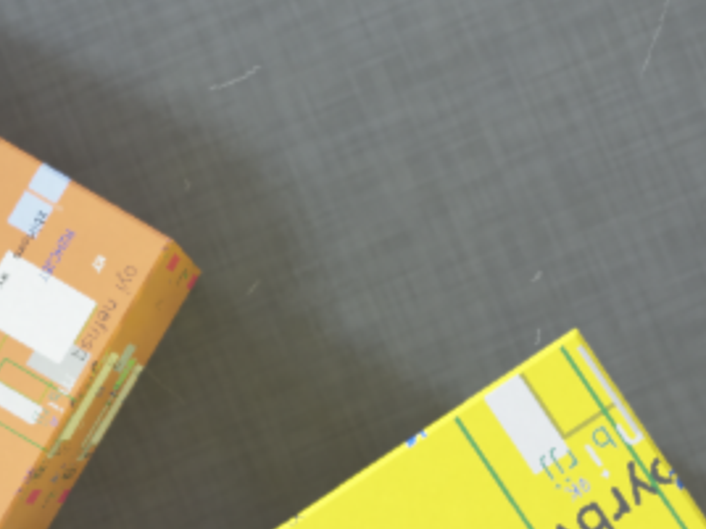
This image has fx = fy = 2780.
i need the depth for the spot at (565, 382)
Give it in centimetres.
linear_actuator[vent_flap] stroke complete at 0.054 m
39.1 centimeters

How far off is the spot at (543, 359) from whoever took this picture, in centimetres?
39.1 centimeters

